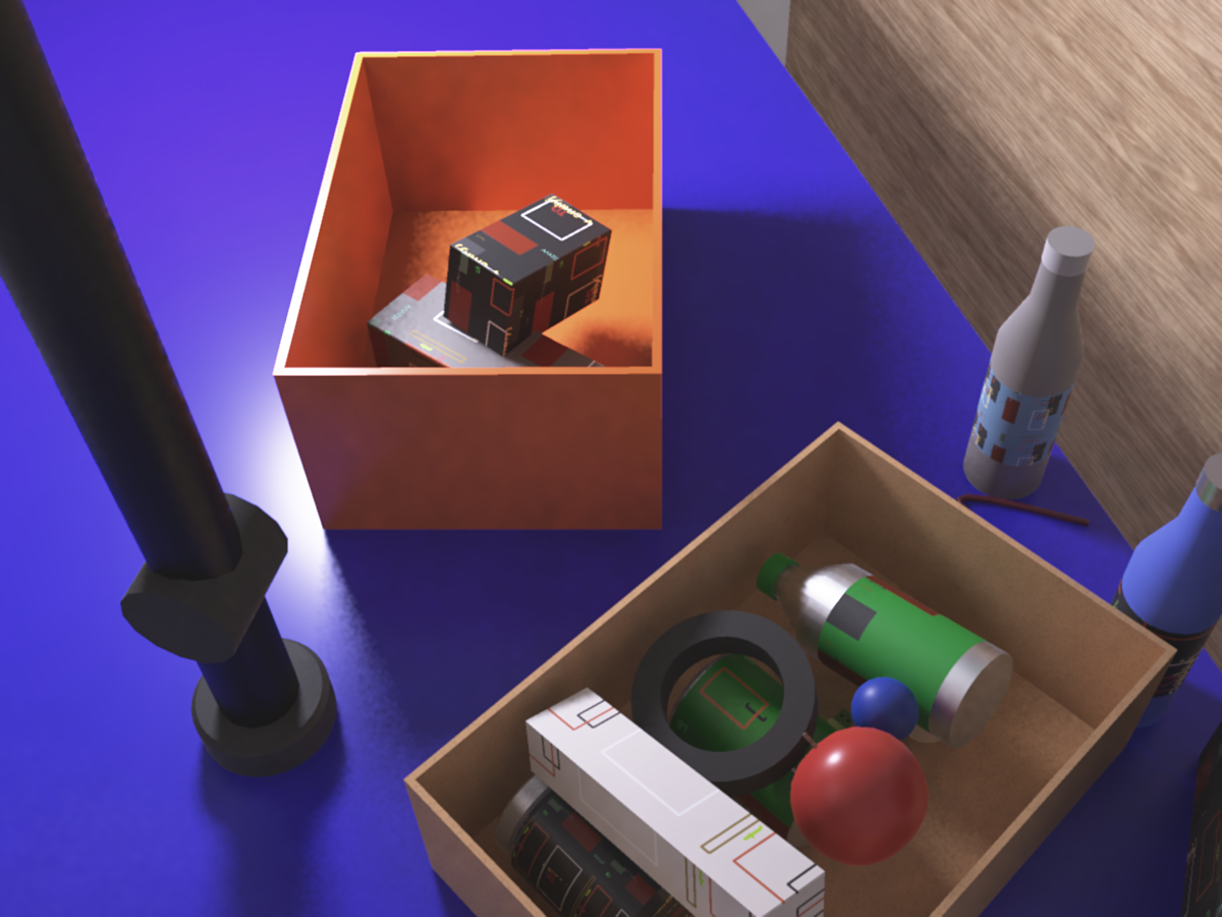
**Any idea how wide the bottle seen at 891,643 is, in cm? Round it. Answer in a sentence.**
The true width of the bottle seen at 891,643 is 6 cm.

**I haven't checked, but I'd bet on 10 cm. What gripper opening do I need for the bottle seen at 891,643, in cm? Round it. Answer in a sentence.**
The bottle seen at 891,643 measures 6 cm across.

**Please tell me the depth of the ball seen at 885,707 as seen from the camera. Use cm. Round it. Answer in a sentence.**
The distance between the lens and the ball seen at 885,707 is 79 cm.

